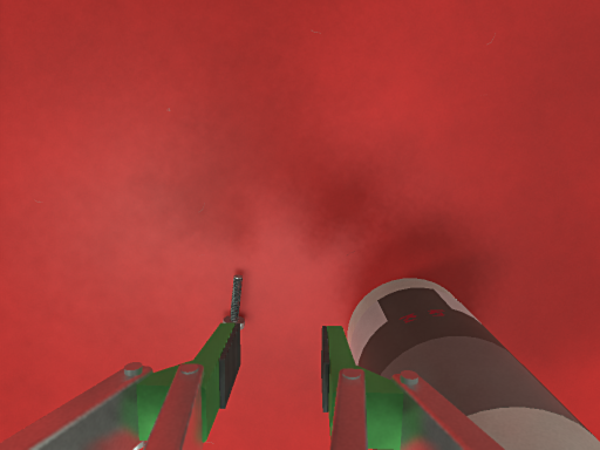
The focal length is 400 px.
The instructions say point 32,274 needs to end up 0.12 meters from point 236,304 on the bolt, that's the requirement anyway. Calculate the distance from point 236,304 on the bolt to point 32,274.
0.114 meters

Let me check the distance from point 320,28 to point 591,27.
0.132 meters

